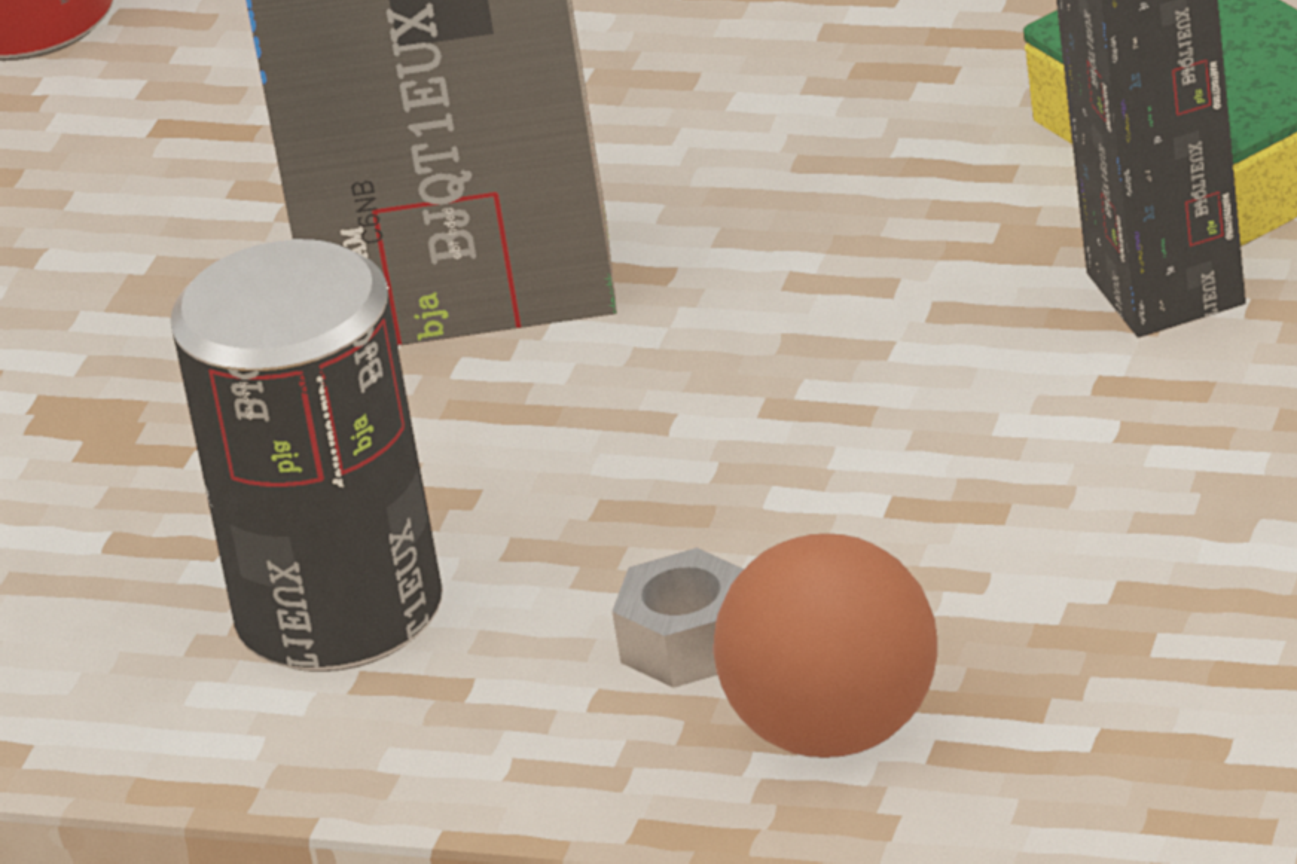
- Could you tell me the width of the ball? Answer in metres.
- 0.07 m
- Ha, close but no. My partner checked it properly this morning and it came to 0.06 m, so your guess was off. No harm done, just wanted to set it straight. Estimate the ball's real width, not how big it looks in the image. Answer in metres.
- 0.06 m
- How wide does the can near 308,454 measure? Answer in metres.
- 0.06 m
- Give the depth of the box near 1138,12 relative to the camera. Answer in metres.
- 1.77 m
